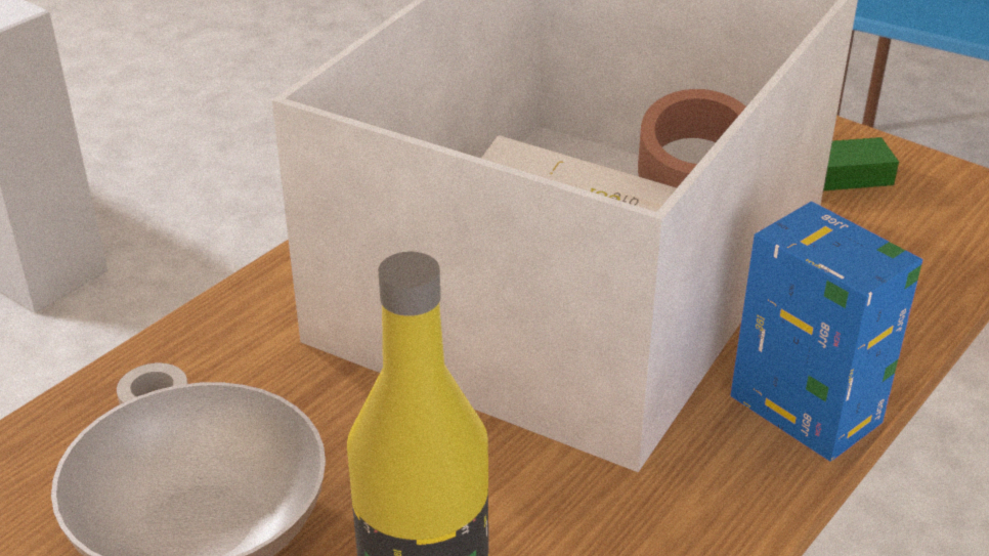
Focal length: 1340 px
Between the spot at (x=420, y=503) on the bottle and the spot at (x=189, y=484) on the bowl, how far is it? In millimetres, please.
about 309 mm

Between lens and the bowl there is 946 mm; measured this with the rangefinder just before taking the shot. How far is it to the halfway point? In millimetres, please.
473 mm

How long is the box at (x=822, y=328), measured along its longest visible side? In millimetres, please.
about 167 mm

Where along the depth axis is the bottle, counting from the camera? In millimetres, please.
about 698 mm

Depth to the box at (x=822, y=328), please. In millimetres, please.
about 926 mm

